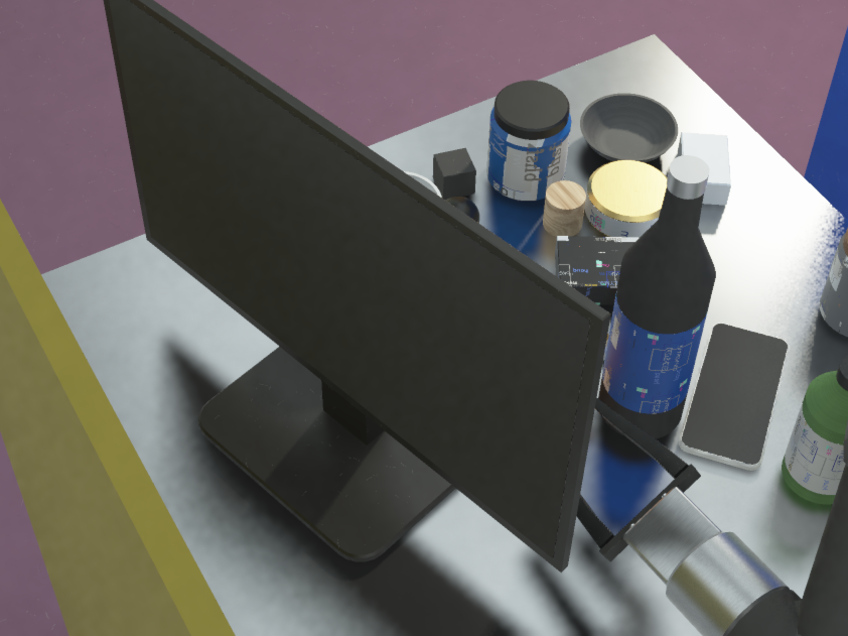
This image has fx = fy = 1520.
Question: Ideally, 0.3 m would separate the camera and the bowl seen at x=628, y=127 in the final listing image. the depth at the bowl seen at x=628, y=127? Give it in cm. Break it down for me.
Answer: Physical size ≈ 10.1 cm
Edges: (580, 124), (678, 130)
Size in pixels = √((678 - 580)² + (130 - 124)²) = 98 px
Depth = focal length × physical size / size in pixels = 1520 × 10.1 / 98 = 156.7 cm
